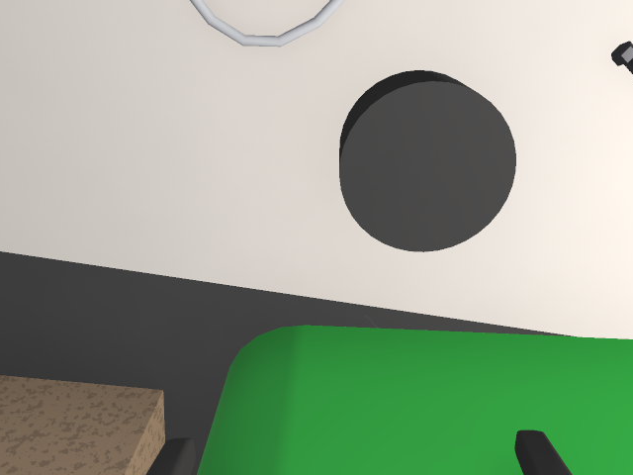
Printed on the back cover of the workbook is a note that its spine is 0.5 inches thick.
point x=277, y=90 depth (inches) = 6.5
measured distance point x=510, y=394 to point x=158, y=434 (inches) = 6
